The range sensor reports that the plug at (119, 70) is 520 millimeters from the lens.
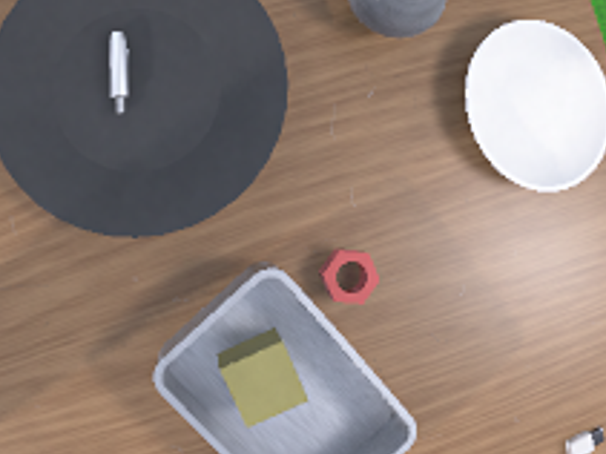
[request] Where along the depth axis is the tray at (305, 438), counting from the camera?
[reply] 574 millimeters
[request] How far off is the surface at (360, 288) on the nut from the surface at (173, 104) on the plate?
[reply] 218 millimeters
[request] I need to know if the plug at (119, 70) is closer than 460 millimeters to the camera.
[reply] no
